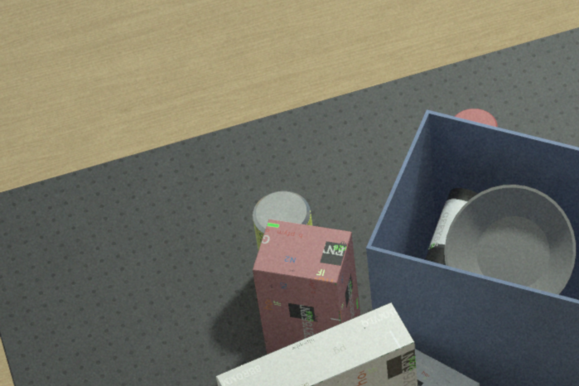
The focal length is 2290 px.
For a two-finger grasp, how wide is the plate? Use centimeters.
It measures about 14 centimetres.
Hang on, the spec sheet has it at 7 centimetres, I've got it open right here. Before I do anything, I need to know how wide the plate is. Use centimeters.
I'll go with the given 7 centimetres.
